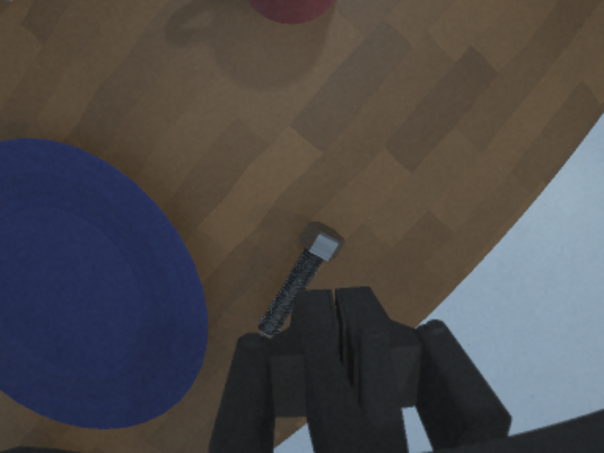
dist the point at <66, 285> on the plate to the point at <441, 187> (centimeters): 28.7
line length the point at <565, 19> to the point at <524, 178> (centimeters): 12.6
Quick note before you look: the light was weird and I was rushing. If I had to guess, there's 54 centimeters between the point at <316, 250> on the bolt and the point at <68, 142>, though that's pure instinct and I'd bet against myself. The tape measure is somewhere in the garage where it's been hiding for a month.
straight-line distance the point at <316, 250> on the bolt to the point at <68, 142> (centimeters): 18.8
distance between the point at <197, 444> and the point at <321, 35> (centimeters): 35.3
